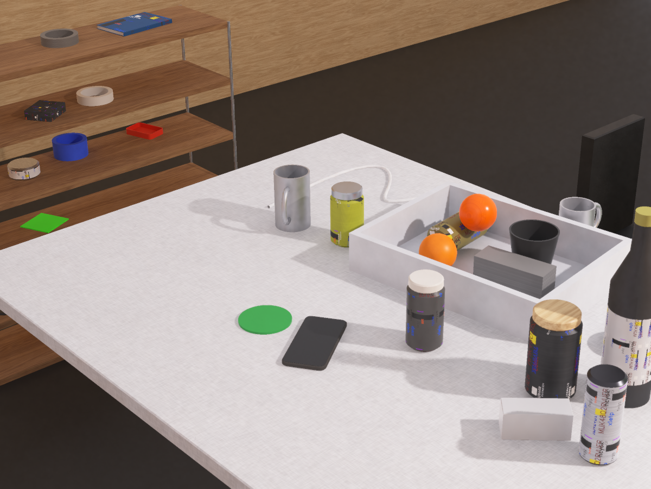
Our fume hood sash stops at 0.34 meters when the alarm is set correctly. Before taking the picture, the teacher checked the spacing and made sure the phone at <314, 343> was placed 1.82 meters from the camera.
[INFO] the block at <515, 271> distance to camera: 1.94 meters
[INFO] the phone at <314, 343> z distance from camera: 1.82 meters
